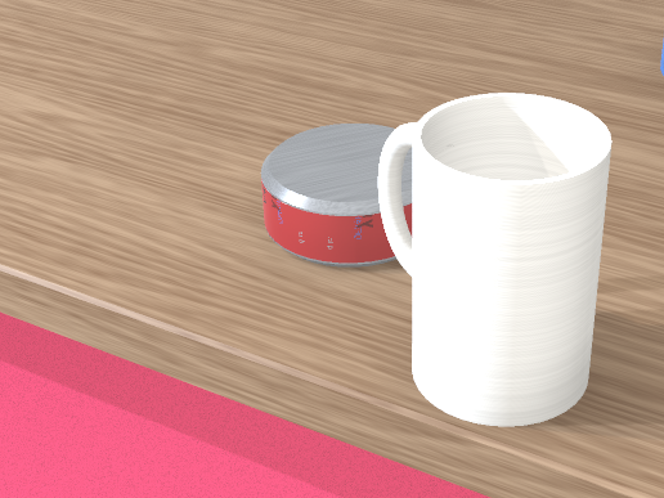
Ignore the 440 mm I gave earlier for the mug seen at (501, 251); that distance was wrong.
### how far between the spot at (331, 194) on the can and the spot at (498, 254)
142 mm

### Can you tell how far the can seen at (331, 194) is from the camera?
581 mm

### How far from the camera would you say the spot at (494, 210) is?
445 mm

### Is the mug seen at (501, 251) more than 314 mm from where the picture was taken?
yes

